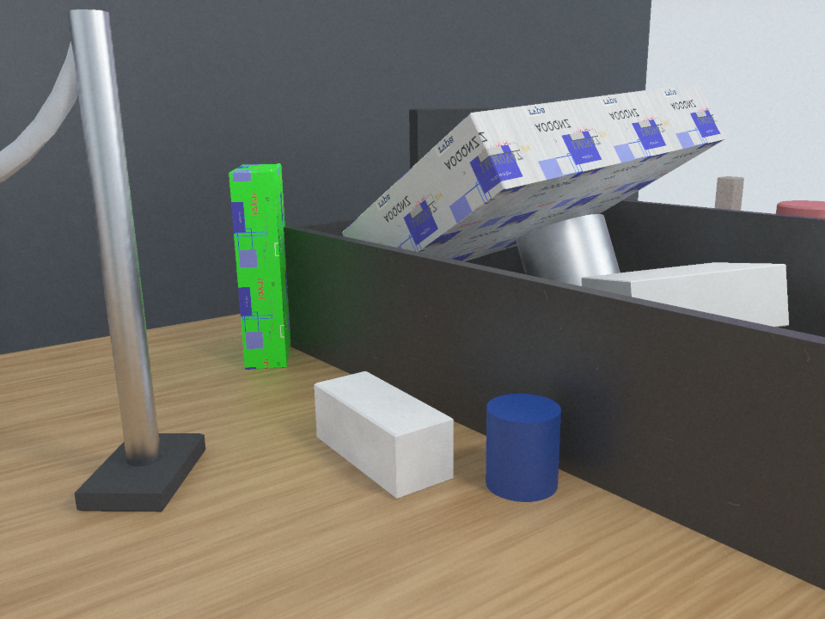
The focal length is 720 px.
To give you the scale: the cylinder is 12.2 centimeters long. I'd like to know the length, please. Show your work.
Real size ≈ 12.2 cm (given)
Answer: 12.2 cm
